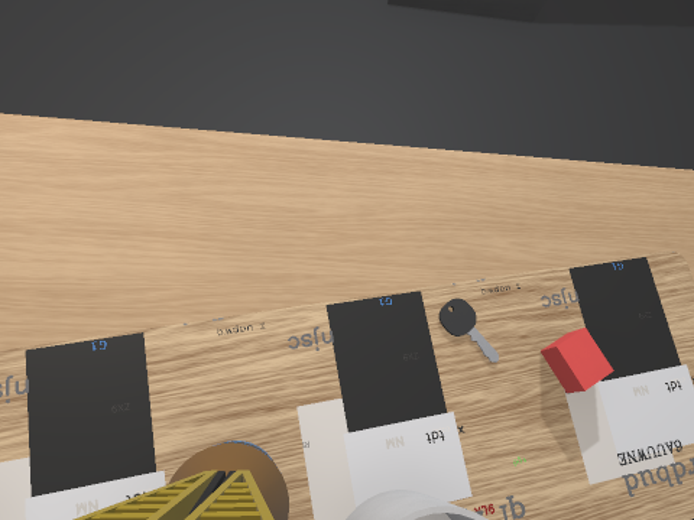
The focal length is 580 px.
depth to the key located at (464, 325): 39 centimeters.
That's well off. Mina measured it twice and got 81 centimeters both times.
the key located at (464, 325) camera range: 81 centimeters.
